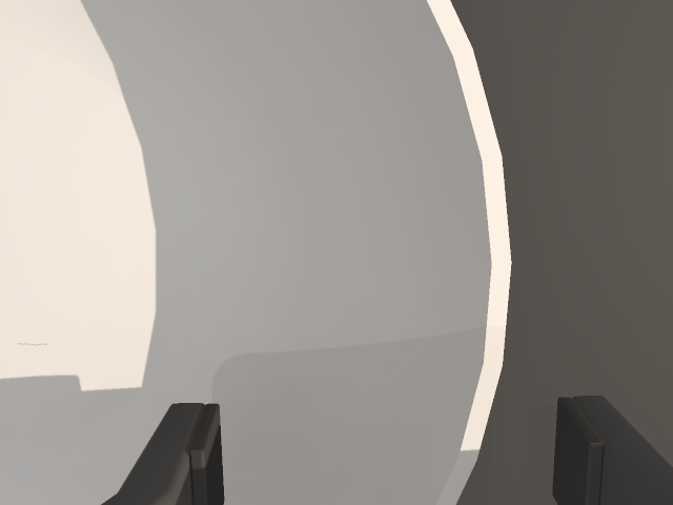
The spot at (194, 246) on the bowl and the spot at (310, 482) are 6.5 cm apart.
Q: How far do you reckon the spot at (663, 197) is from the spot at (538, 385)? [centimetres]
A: 6 cm
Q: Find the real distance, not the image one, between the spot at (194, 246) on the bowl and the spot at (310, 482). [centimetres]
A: 6.5 cm
